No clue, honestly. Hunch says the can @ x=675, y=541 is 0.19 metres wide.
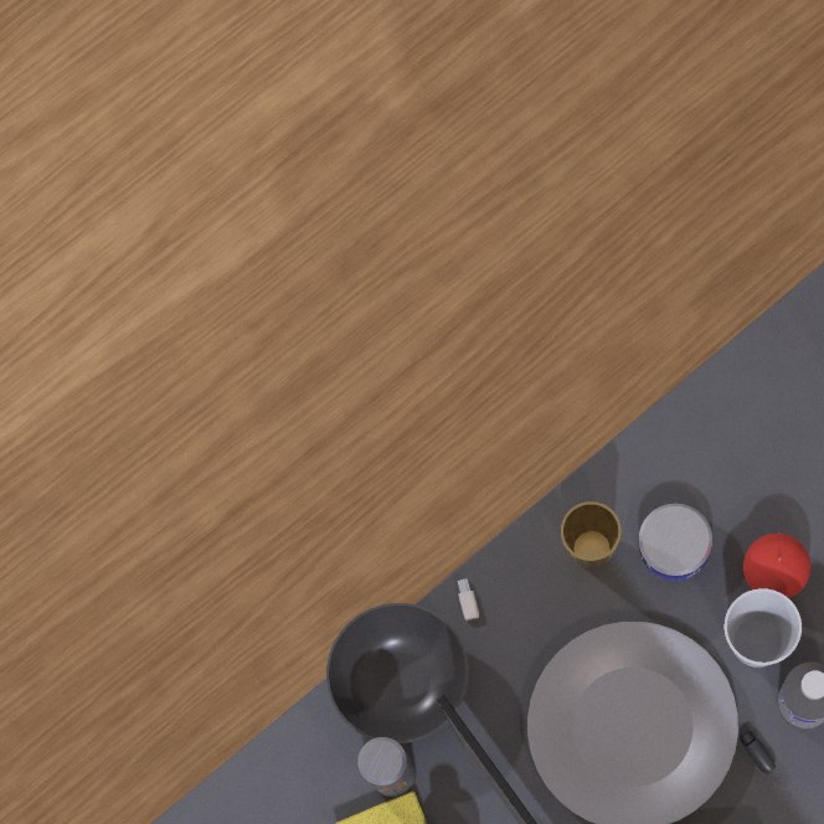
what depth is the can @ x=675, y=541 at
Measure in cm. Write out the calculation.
Actual size ≈ 8.3 cm
Opposite edges: (639, 541), (711, 541)
Size in the image = 711 - 639 = 72 px
Focal length ≈ 2310 px
Depth = focal length · actual size / size in the image = 2310 · 8.3 / 72 = 266.3 cm
